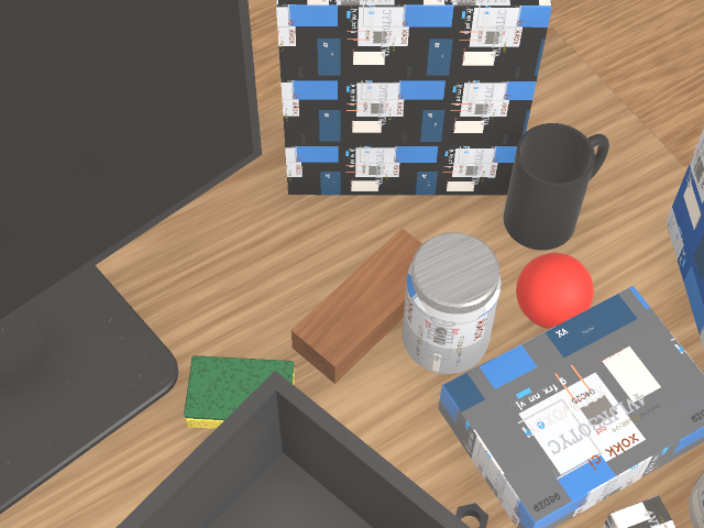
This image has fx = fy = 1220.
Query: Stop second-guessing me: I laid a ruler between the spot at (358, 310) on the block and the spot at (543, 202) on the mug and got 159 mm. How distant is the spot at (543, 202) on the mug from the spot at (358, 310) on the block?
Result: Between the spot at (358, 310) on the block and the spot at (543, 202) on the mug, the distance is 159 mm.
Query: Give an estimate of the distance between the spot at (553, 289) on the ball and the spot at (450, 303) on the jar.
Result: Taking depth into account, the spot at (553, 289) on the ball and the spot at (450, 303) on the jar are 100 mm apart.
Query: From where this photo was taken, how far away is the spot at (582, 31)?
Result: The spot at (582, 31) has a depth from the camera of 1872 mm.
